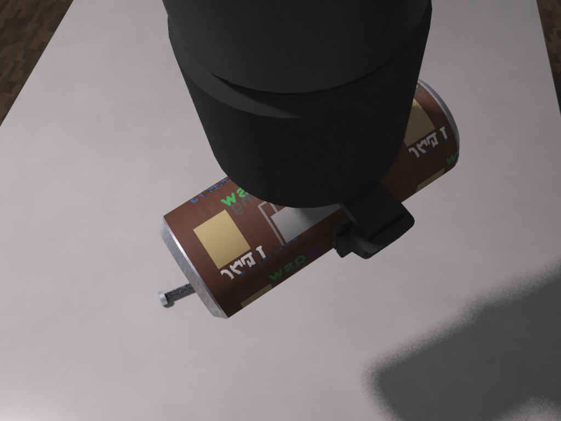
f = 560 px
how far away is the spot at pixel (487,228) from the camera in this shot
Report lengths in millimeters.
486
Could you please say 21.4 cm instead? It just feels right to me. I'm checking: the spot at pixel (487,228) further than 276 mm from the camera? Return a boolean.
True
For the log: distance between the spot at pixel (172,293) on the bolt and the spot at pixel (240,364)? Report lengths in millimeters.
75
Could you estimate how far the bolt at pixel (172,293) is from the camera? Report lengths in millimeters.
426
